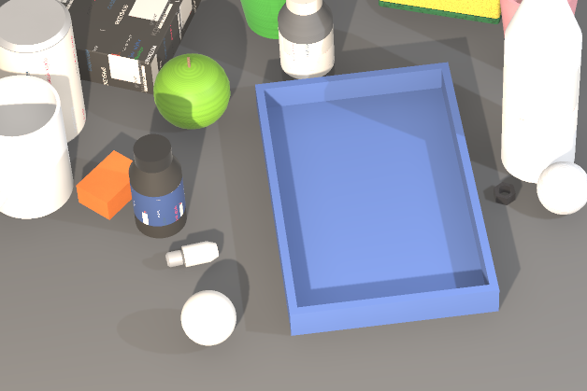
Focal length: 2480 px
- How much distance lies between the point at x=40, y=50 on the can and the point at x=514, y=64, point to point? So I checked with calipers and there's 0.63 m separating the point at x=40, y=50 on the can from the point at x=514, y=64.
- 0.63 m
